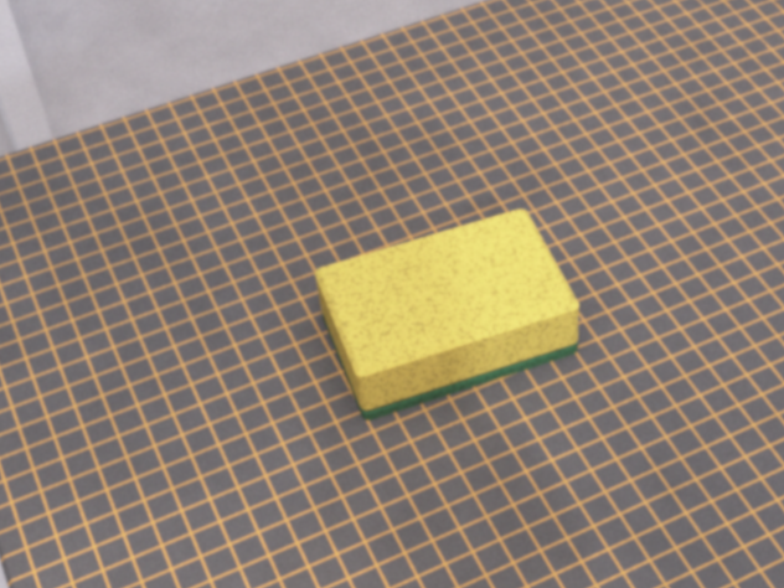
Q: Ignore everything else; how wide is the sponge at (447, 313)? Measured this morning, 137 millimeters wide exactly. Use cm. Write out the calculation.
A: Physical size = 13.7 cm (your figure)
No estimate is needed, so the answer is 13.7 cm.
